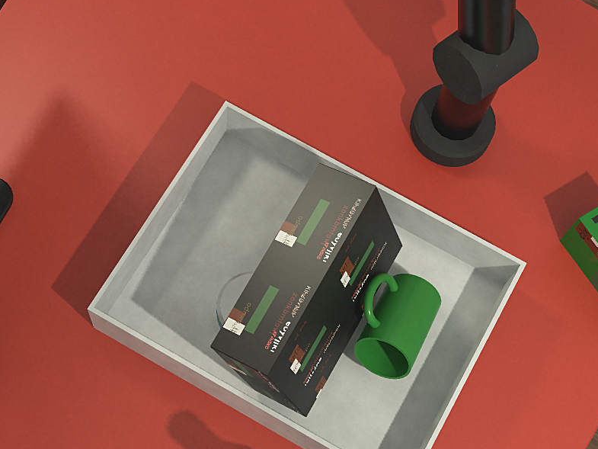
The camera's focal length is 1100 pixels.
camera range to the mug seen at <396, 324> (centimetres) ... 121.4
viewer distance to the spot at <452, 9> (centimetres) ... 147.2
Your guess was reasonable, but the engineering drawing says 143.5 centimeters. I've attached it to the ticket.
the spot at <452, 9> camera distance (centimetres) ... 143.5
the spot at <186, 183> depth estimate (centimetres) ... 128.4
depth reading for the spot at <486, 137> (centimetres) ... 133.3
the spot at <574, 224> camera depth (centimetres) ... 127.5
